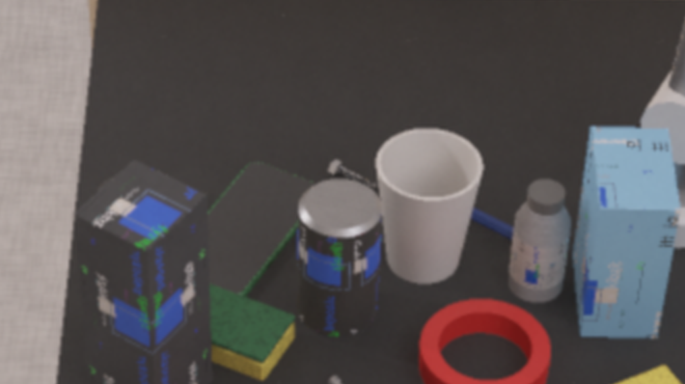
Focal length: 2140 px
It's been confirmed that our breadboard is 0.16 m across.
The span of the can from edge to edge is 0.06 m.
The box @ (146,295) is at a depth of 1.56 m.
